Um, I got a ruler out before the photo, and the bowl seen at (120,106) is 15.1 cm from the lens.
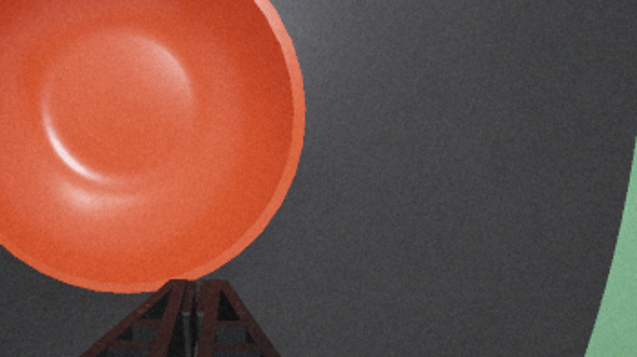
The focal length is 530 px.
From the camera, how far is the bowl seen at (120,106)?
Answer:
15.1 cm
